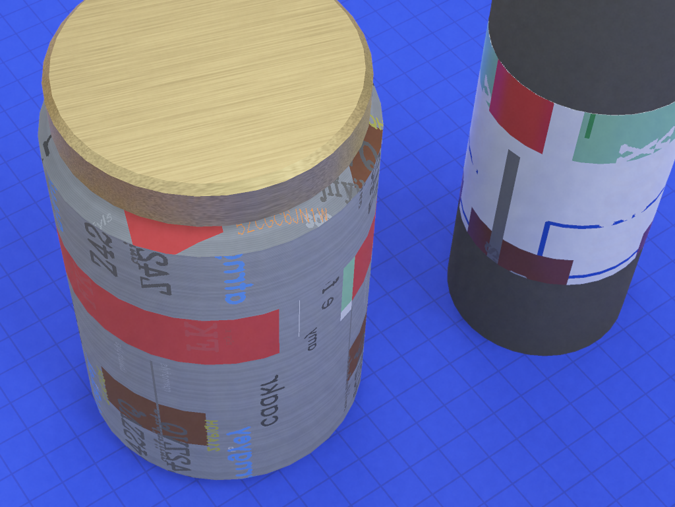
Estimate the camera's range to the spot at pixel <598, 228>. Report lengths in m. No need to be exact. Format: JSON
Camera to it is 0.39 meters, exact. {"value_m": 0.39}
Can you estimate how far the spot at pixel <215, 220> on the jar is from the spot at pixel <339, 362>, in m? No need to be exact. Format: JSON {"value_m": 0.09}
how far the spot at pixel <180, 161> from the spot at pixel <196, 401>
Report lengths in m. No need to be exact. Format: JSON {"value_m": 0.09}
